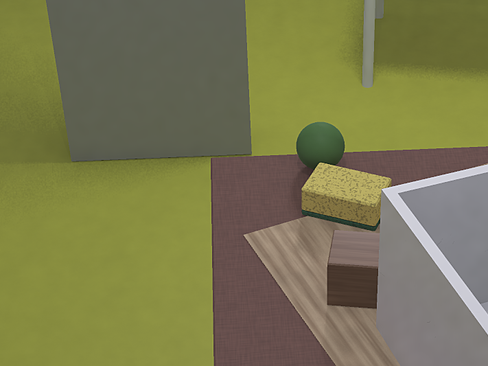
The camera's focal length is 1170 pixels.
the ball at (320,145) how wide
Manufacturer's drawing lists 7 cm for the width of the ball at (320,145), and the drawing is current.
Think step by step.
Physical span ≈ 7.0 cm, as given
Answer: 7.0 cm
